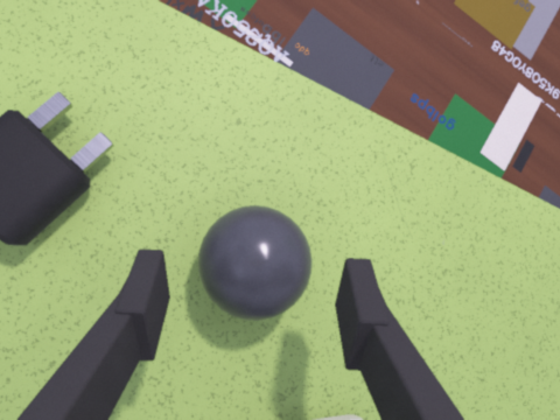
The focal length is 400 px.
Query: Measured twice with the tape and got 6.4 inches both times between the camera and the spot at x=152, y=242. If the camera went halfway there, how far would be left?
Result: 3.2 inches
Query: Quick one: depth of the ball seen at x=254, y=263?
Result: 5.1 inches
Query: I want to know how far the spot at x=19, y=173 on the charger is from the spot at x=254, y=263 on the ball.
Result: 3.5 inches
